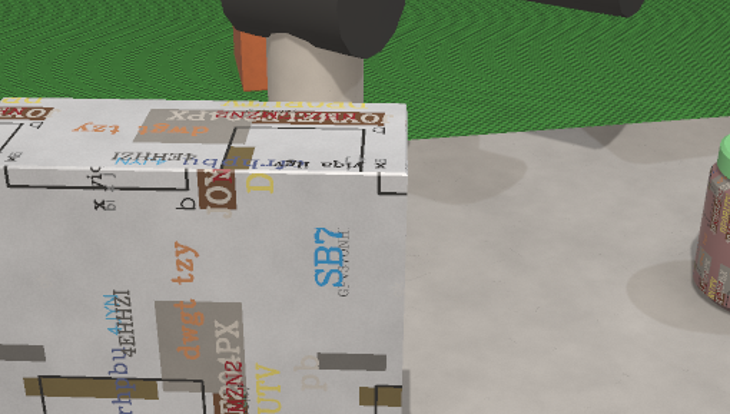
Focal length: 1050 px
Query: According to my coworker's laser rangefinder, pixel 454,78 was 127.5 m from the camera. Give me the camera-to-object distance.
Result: It looks closer to 127.5 inches, so I'd double-check that 127.5 m.
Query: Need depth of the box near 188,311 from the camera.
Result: 14.6 inches
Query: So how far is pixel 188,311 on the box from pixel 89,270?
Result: 1.5 inches
